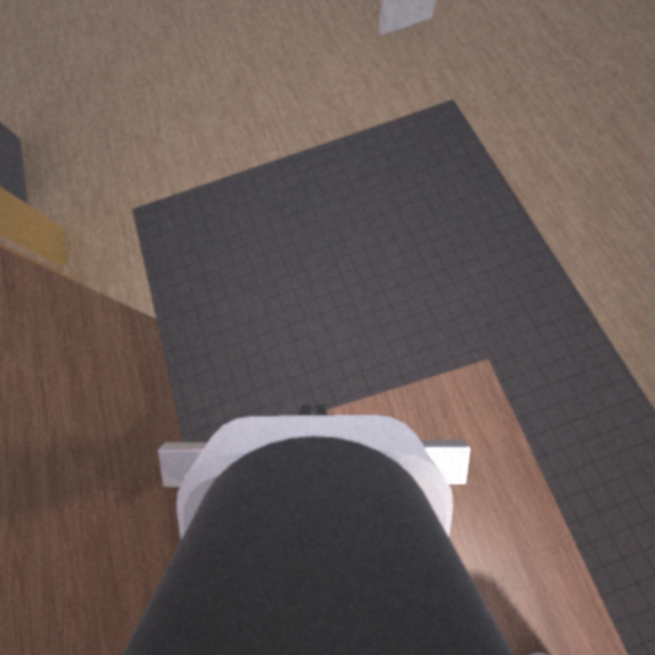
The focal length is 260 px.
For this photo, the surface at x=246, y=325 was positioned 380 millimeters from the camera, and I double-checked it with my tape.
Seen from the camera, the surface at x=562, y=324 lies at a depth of 385 millimeters.
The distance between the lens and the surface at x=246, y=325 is 380 millimeters.
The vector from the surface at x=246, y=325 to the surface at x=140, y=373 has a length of 465 millimeters.
